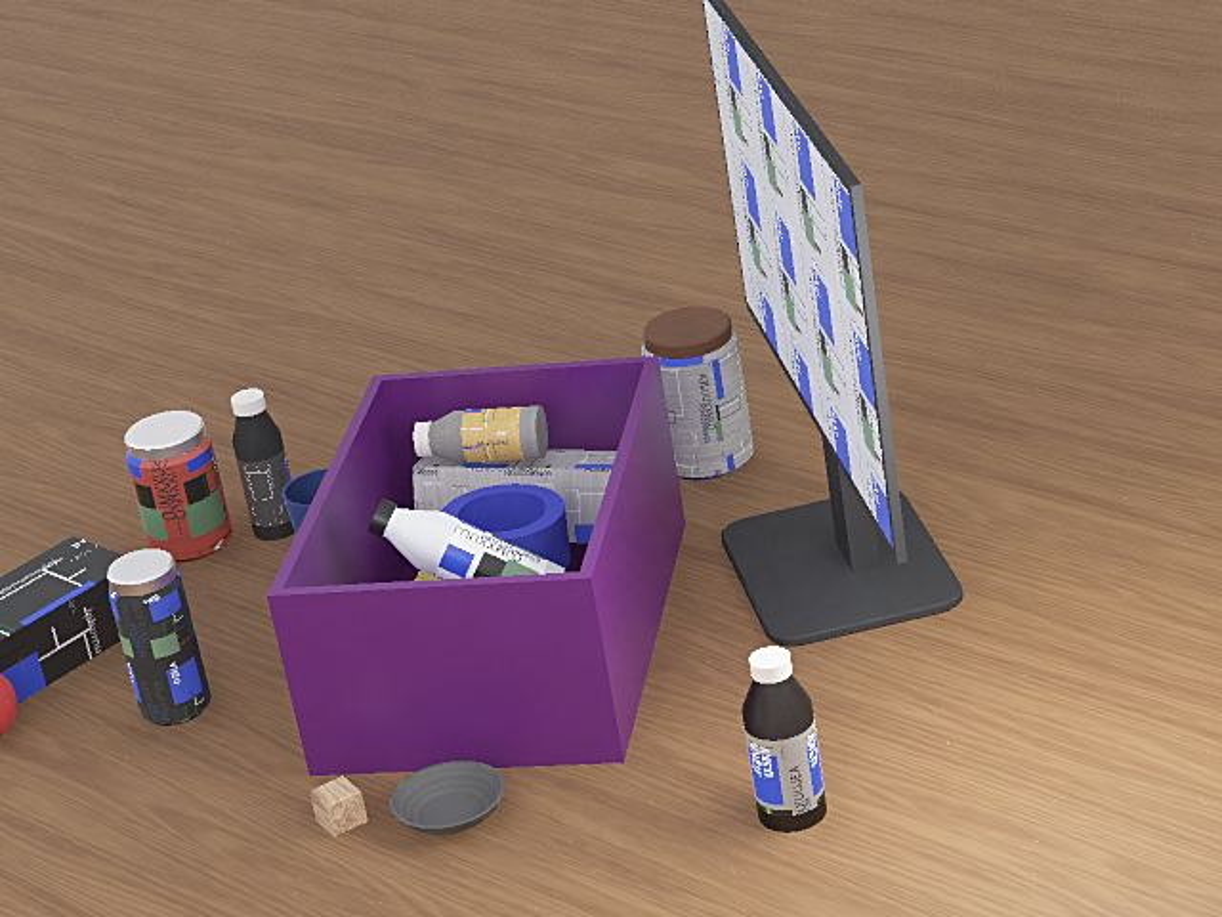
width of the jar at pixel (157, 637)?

approx. 0.06 m

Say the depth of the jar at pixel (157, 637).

approx. 2.45 m

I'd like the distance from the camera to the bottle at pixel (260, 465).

approx. 2.73 m

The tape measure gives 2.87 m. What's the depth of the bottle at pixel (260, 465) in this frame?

2.87 m

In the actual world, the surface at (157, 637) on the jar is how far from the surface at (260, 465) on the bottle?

approx. 0.33 m

